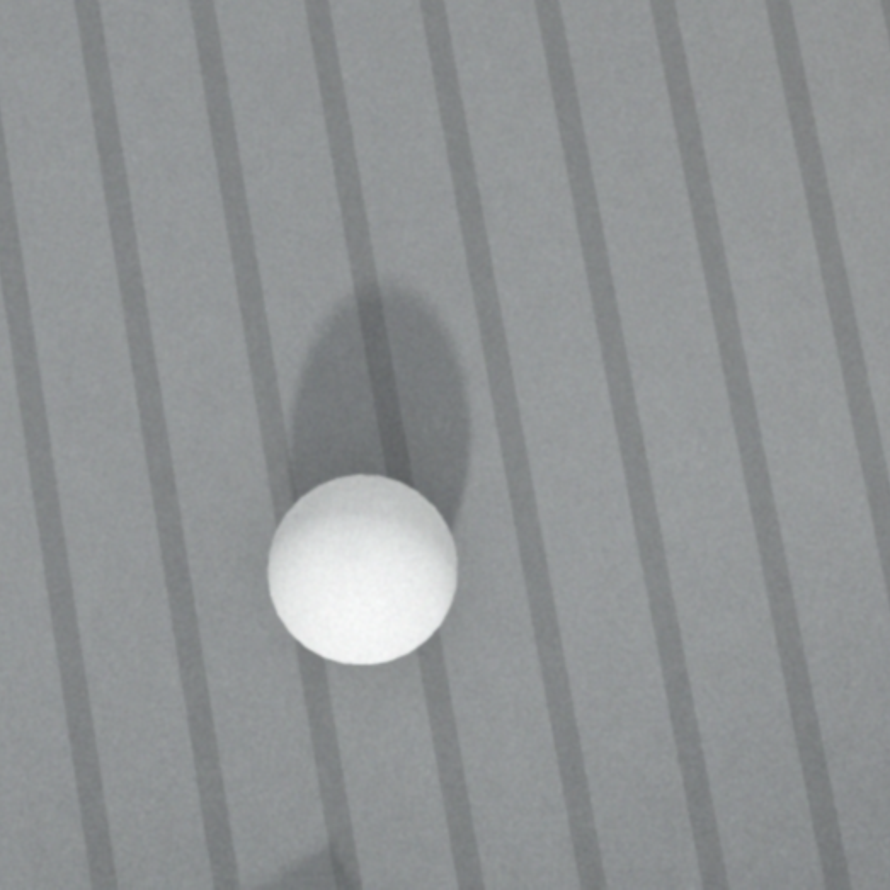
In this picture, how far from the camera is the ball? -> 0.396 m.
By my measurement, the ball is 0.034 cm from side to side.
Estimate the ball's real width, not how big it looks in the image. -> Roughly 0.034 m. The 0.034 cm figure must have the wrong number or unit.
